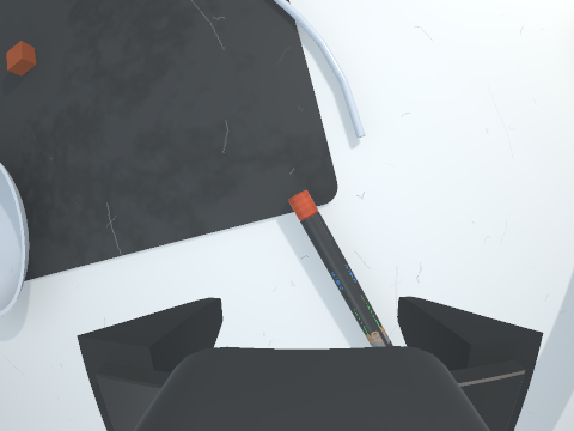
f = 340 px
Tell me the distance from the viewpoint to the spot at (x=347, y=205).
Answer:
0.19 metres
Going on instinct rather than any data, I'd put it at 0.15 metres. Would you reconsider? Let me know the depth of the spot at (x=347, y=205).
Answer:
0.19 metres
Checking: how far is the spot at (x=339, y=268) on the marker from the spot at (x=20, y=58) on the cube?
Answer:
0.26 metres
